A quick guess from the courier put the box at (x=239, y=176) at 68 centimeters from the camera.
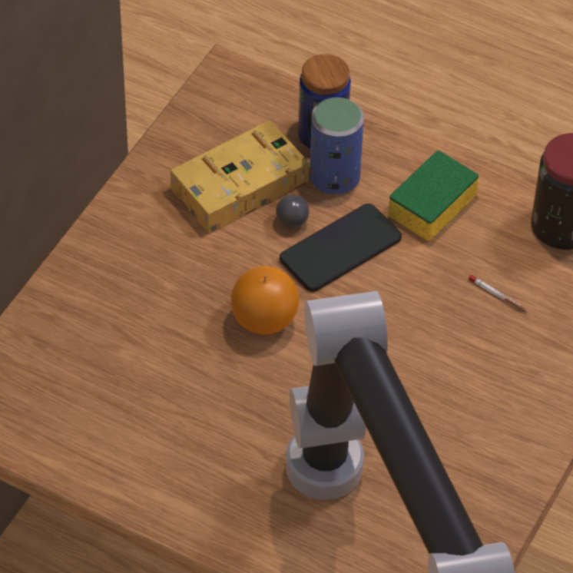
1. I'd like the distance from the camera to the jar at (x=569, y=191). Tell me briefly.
Looks like 290 centimeters.
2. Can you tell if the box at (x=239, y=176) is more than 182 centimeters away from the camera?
Yes
